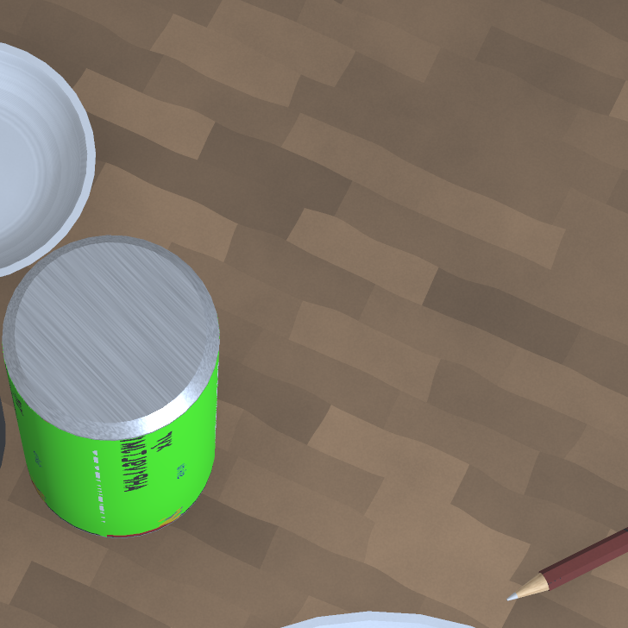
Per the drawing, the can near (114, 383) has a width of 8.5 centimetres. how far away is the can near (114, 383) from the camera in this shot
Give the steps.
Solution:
True size = 8.5 cm (given)
Opposite edges: (9, 382), (216, 390)
Size in the image = sqrt((216 - 9)^2 + (390 - 382)^2) = 207 px
Focal length: about 2410 px
Depth = focal length * true size / size in the image = 2410 * 8.5 / 207 = 99.0 cm
